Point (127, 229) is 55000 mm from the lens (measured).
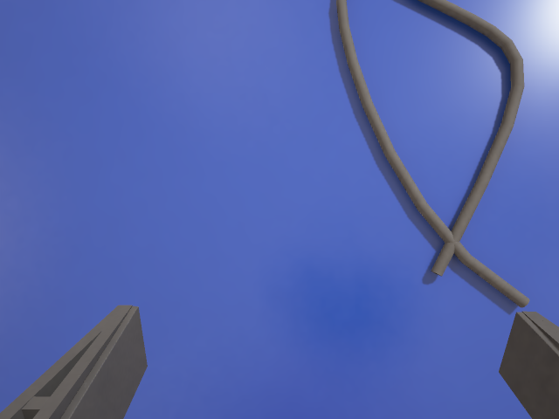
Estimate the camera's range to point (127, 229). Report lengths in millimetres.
Roughly 213 mm. The 55000 mm figure must have the wrong number or unit.

